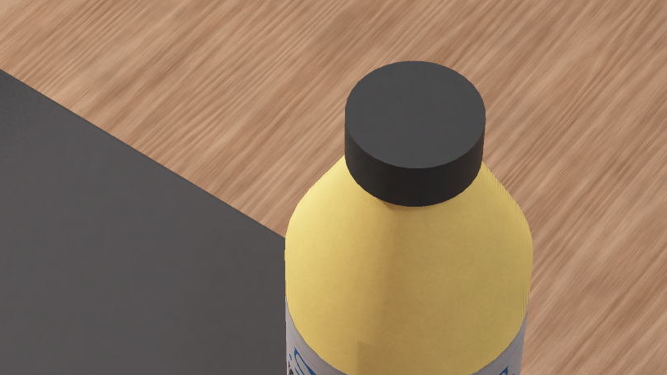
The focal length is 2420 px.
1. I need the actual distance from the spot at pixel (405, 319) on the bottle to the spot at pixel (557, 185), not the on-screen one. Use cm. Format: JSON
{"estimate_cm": 136.8}
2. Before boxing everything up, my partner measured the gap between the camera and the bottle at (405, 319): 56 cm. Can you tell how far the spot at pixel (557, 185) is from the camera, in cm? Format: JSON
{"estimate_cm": 199.5}
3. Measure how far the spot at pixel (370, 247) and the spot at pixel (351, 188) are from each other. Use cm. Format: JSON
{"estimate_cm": 1.4}
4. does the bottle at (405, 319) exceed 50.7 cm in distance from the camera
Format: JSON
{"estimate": true}
